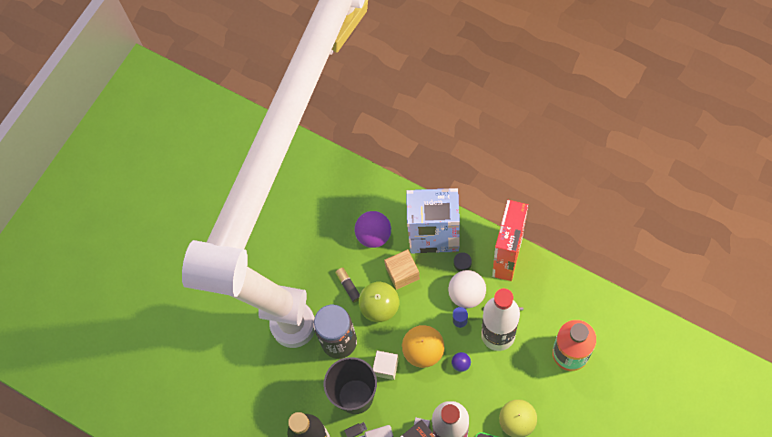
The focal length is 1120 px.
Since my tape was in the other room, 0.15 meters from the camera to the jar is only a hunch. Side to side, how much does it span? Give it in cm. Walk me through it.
Distance ≈ 185.5 cm
Endpoints: (317, 337), (352, 326)
Size in pixels = sqrt((352 - 317)^2 + (337 - 326)^2) = 37 px
Actual size = distance * size in pixels / focal length = 185.5 * 37 / 1120 = 6.1 cm
